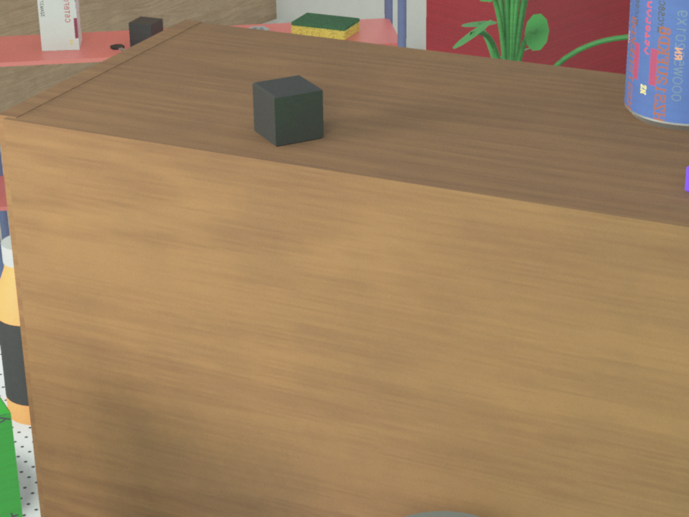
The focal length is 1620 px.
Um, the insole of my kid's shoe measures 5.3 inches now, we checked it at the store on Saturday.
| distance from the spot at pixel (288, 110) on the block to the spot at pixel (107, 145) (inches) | 3.9 |
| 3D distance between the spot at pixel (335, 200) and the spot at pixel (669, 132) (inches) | 6.9 |
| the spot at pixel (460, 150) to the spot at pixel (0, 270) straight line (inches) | 92.9 |
